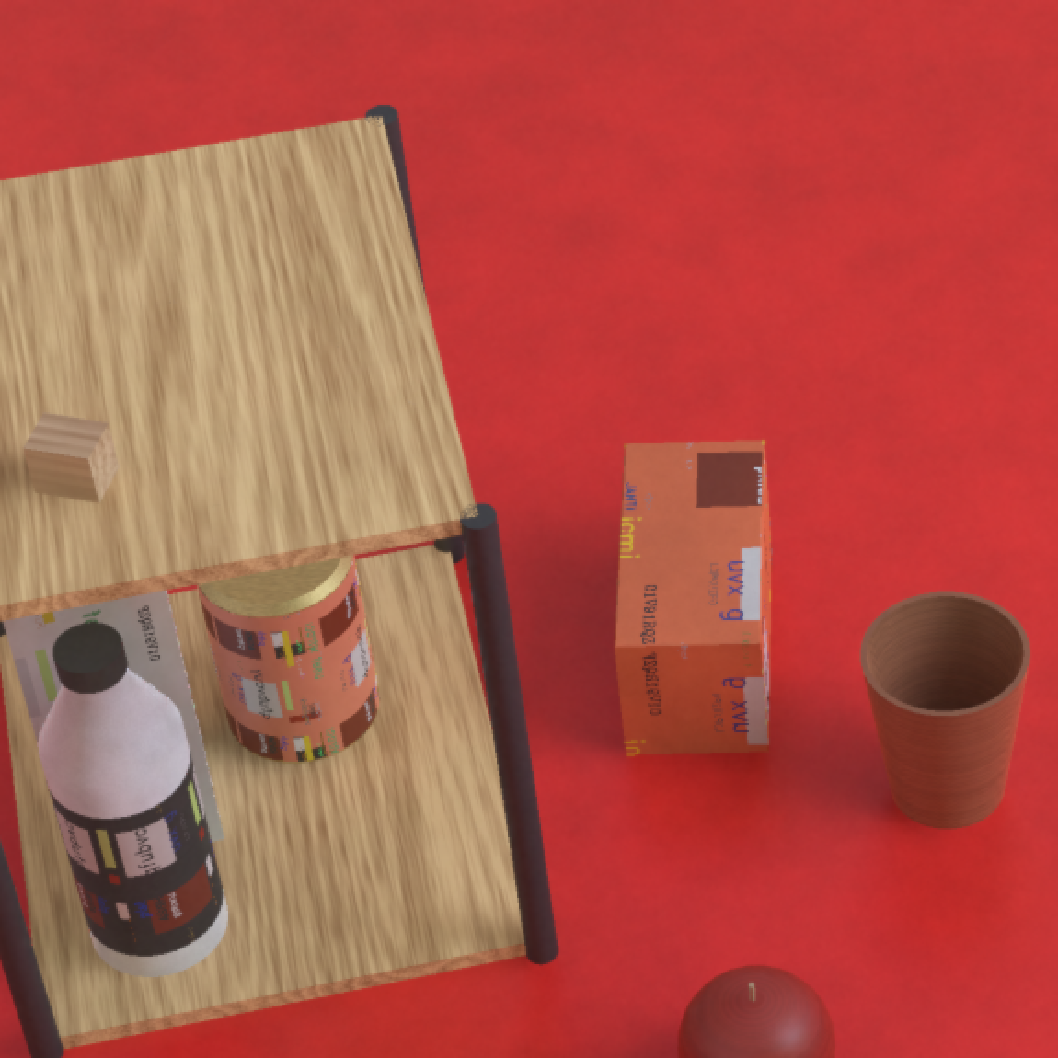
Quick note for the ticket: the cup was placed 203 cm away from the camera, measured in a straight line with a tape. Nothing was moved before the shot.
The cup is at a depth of 203 cm.
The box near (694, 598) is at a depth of 202 cm.
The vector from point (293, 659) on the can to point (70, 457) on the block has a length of 28 cm.
